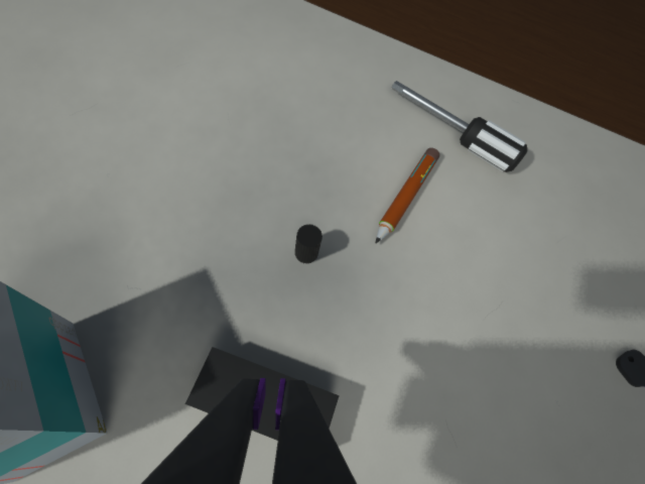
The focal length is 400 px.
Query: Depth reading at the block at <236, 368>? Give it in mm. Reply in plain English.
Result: Close to 207 millimeters.
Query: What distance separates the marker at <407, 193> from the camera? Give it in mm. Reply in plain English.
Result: About 280 millimeters.
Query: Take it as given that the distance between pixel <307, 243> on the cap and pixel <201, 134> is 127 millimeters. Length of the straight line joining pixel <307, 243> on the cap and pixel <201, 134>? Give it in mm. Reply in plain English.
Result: You said it's 127 millimeters.
